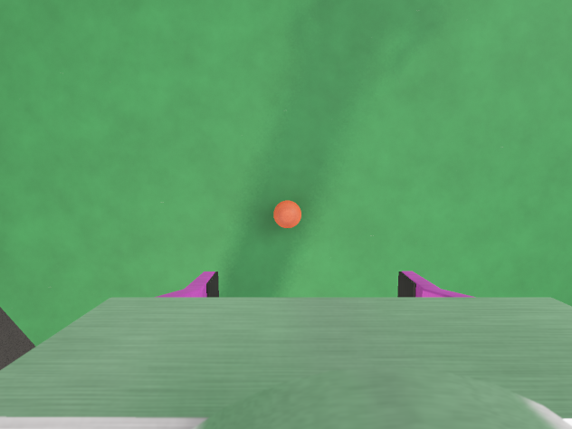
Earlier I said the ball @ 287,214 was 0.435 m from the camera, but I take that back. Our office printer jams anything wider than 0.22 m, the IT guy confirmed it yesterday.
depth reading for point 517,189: 0.397 m
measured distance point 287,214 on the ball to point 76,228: 0.293 m
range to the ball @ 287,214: 0.364 m
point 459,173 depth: 0.393 m
